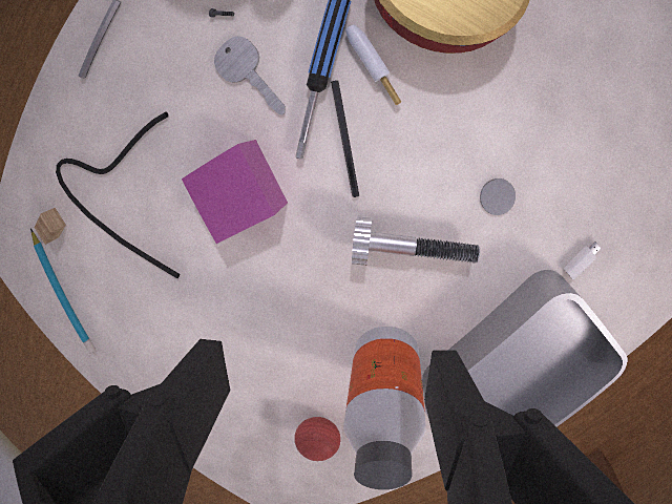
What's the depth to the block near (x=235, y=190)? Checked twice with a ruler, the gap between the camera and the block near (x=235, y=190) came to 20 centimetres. 20 centimetres
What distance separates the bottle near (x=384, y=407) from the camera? 18.1 centimetres
